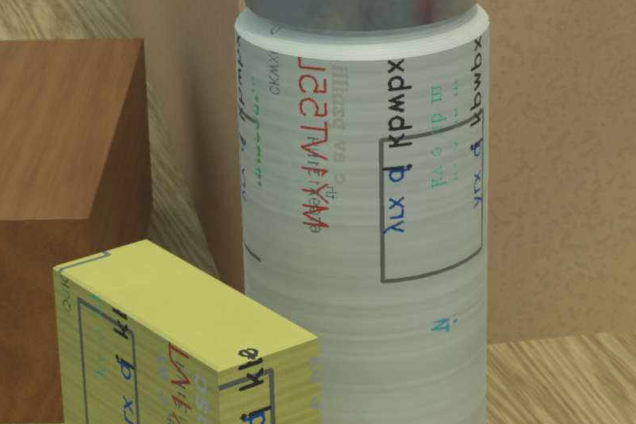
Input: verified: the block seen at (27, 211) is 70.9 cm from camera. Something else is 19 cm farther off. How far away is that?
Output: 89.9 cm.
